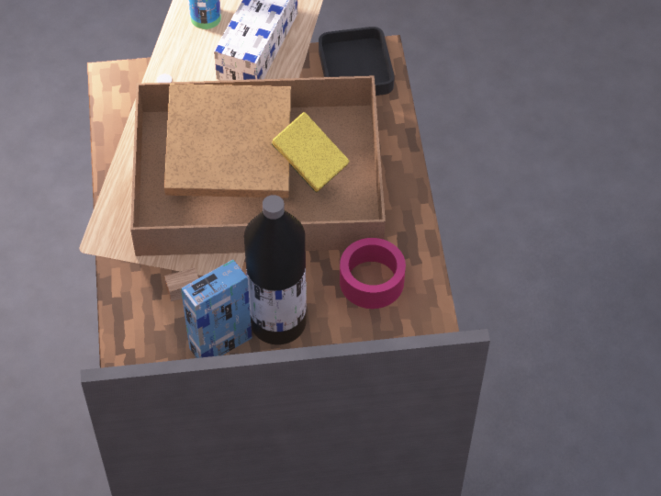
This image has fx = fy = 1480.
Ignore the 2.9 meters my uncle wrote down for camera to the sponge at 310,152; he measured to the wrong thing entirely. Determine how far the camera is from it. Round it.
2.4 meters.

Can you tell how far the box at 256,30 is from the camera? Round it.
2.6 meters.

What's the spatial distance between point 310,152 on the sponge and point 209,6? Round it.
0.4 meters.

